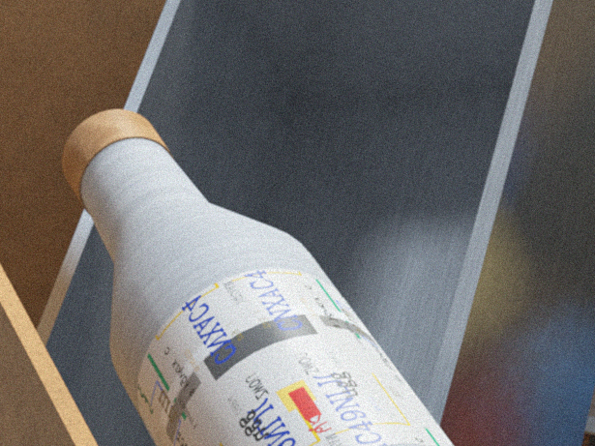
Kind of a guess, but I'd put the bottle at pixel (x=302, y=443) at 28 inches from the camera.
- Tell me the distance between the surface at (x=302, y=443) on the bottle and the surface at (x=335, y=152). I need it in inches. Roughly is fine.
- 10 inches
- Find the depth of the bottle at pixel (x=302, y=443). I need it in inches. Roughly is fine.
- 19 inches
